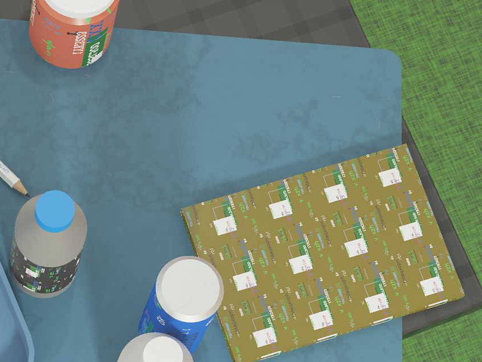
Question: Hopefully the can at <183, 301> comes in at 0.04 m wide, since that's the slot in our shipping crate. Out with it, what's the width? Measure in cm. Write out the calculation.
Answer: Depth ≈ 152.8 cm
Endpoints: (152, 289), (214, 314)
Span in the image = √((214 − 152)² + (314 − 289)²) = 67 px
Focal length ≈ 1990 px
Actual span = depth × span in the image ÷ focal length = 152.8 × 67 ÷ 1990 = 5.1 cm
